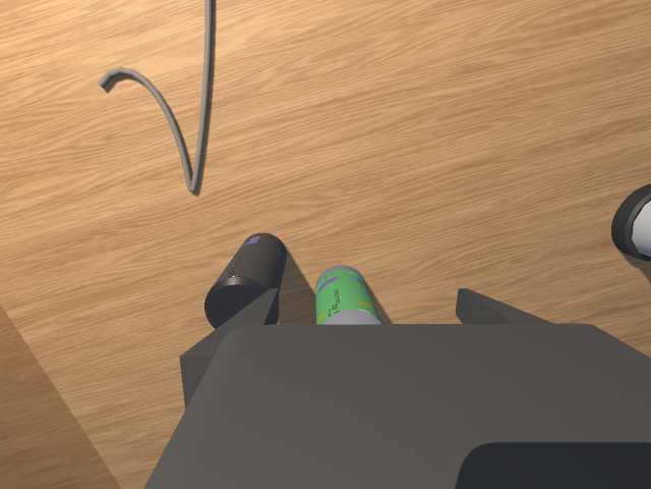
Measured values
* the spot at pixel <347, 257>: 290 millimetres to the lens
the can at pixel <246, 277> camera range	183 millimetres.
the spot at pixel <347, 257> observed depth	290 millimetres.
